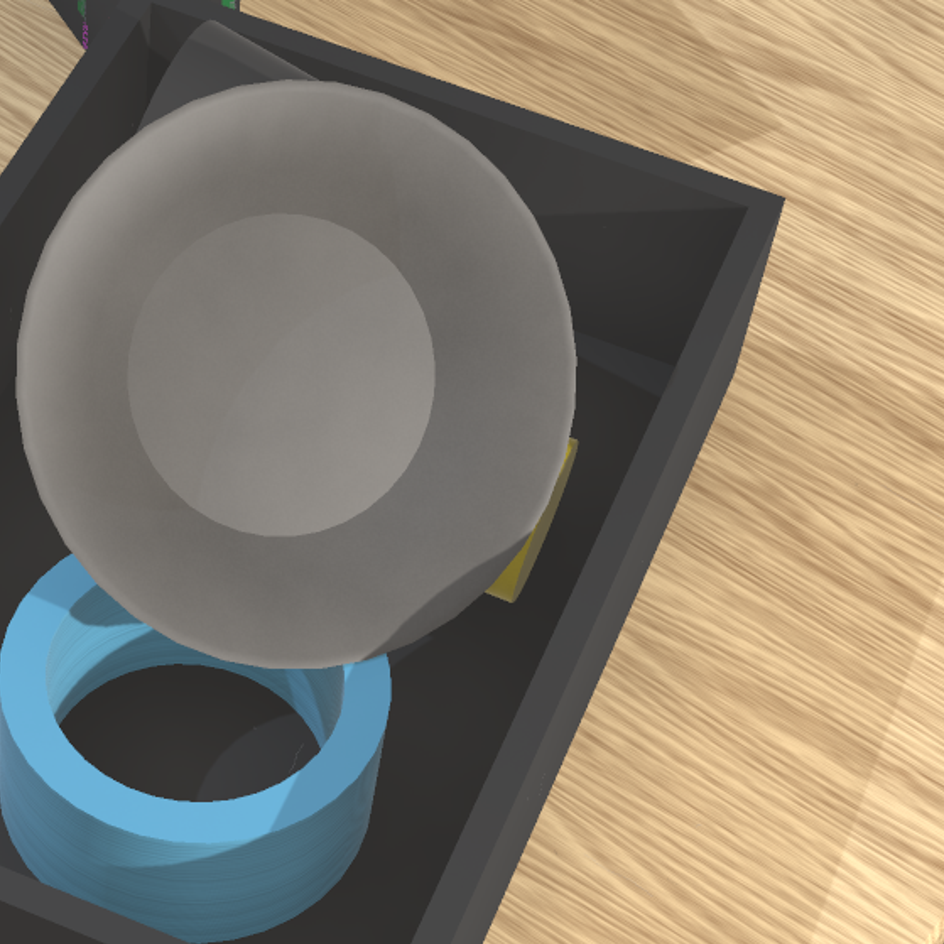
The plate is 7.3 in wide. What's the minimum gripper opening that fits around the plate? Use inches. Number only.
7.3
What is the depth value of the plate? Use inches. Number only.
39
